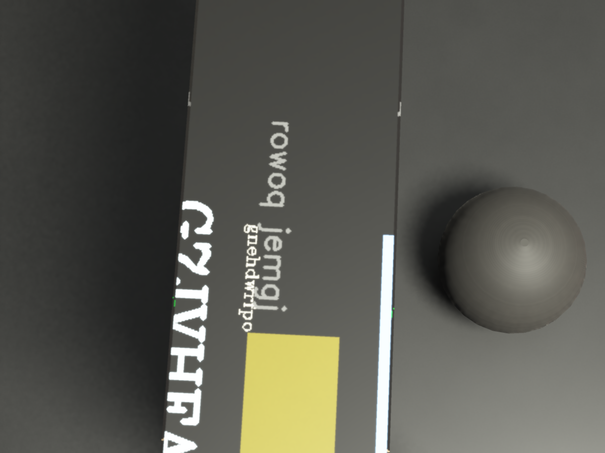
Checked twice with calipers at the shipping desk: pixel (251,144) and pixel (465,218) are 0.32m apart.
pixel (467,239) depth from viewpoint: 0.69m.
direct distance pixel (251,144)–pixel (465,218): 0.32m.
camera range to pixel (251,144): 0.4m.
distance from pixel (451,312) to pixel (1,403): 0.28m.
